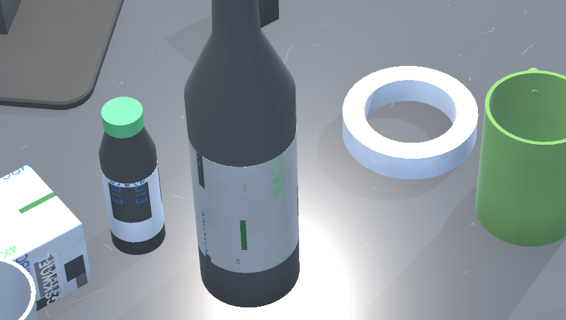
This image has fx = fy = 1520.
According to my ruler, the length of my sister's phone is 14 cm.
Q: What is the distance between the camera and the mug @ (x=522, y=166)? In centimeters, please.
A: 111.8
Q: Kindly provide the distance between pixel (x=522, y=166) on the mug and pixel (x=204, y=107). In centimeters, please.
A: 25.5
